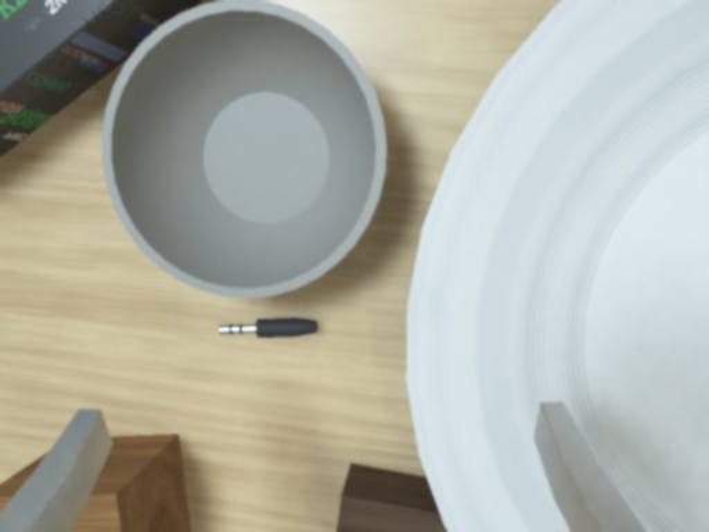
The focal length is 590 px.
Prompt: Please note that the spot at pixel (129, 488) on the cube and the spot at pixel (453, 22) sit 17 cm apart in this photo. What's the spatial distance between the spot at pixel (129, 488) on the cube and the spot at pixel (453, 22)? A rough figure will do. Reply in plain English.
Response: Straight-line distance, the spot at pixel (129, 488) on the cube to the spot at pixel (453, 22): 17 cm.

